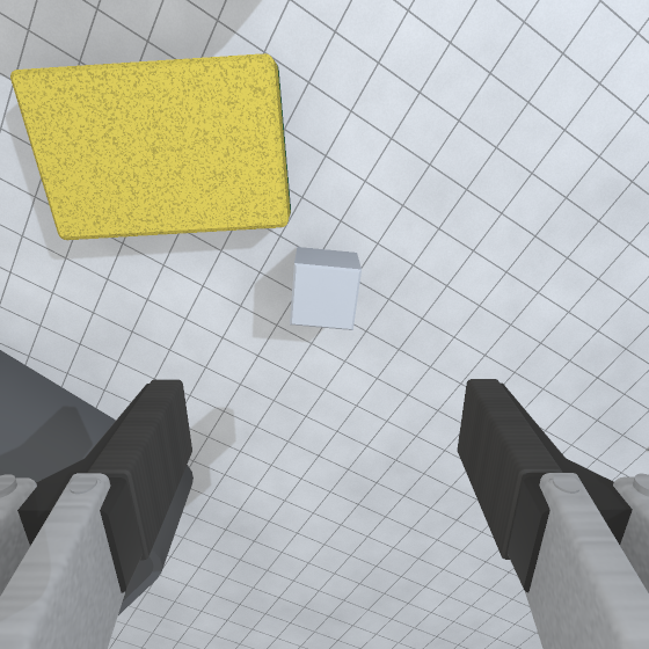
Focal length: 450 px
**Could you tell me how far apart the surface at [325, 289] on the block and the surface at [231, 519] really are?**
Roughly 19.9 centimetres

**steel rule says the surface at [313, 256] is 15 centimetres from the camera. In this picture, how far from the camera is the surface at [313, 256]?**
15 centimetres

